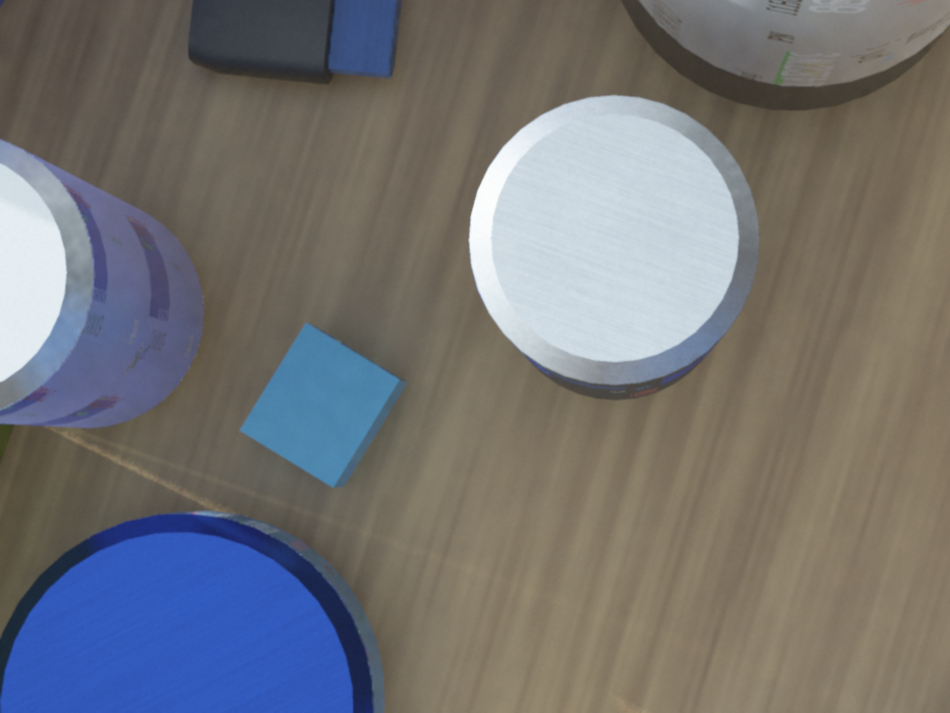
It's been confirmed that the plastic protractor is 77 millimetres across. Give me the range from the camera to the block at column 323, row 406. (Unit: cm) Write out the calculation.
True span ≈ 2.6 cm
Endpoints: (274, 376), (374, 437)
Span in pixels = √((374 − 274)² + (437 − 376)²) = 117 px
Focal length ≈ 2570 px
Distance = focal length × true span / span in pixels = 2570 × 2.6 / 117 = 57.1 cm
